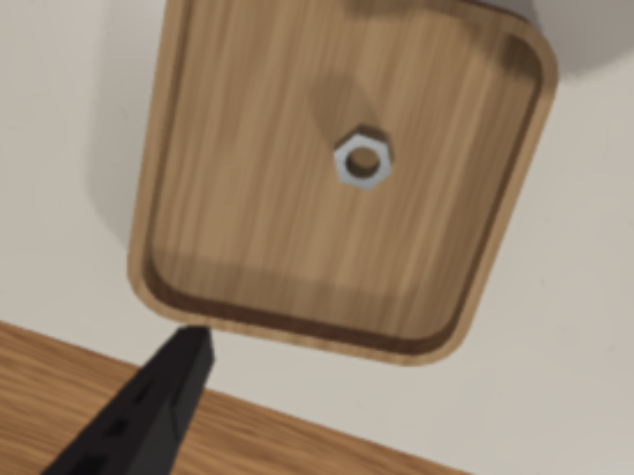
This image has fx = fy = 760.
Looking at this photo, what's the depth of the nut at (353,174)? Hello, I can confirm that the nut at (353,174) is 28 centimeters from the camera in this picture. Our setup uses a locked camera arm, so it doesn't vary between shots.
28 centimeters
